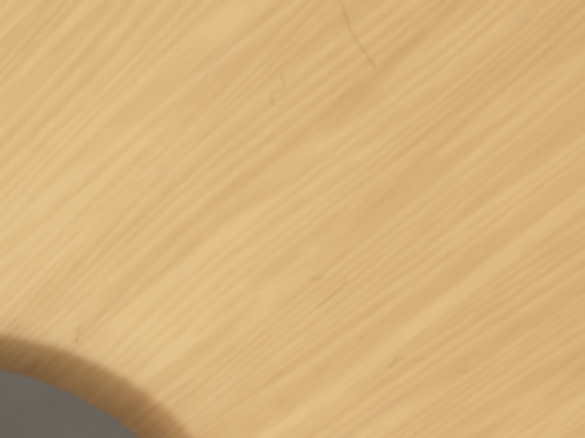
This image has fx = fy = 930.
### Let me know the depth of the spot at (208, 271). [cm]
38 centimeters.

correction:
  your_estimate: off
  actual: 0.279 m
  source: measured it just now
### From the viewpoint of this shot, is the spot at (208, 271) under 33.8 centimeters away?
Yes.

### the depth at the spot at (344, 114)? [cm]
26.8 centimeters.

